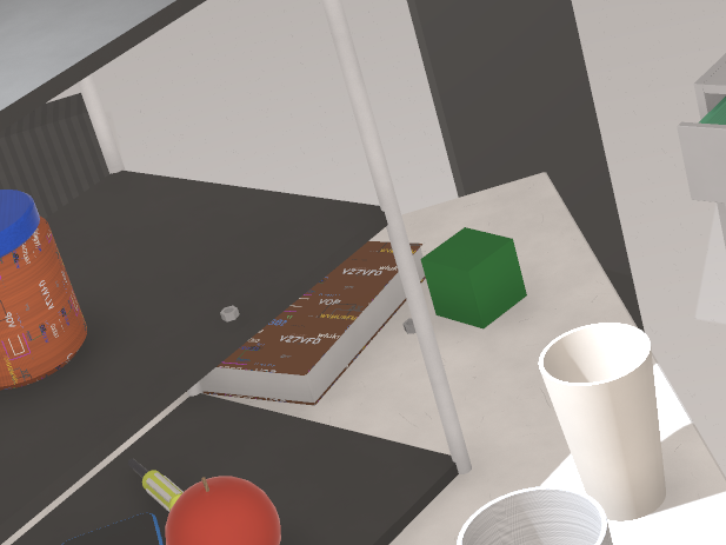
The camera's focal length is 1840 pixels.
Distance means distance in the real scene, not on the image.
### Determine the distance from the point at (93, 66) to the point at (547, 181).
Approximately 72.7 centimeters.

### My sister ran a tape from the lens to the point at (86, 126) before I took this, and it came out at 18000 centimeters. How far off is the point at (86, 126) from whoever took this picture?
It looks closer to 388.2 centimeters, so I'd double-check that 18000 centimeters.

